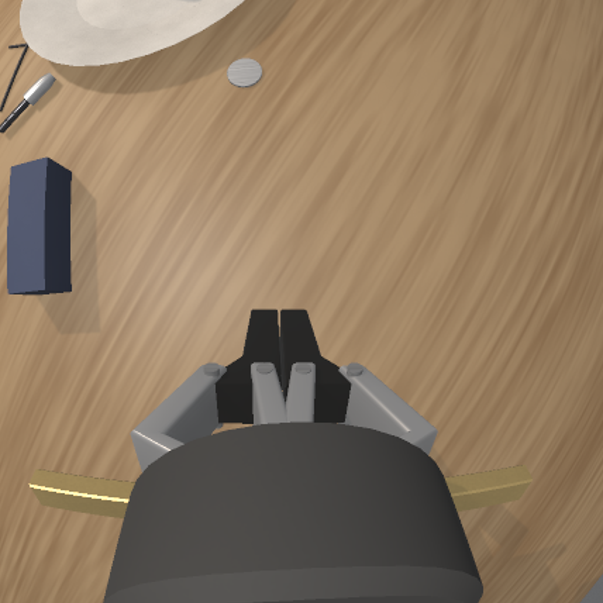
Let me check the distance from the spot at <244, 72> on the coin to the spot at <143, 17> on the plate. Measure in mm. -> 92
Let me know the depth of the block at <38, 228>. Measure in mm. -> 186
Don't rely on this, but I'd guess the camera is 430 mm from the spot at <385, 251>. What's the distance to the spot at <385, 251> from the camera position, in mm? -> 220
